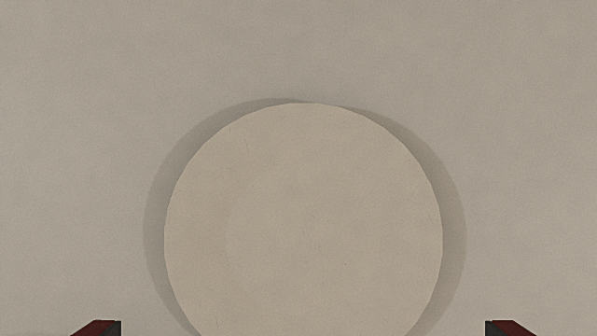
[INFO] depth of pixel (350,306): 12 inches
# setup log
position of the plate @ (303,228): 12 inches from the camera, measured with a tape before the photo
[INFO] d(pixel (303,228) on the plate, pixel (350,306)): 3 inches
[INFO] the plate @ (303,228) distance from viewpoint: 12 inches
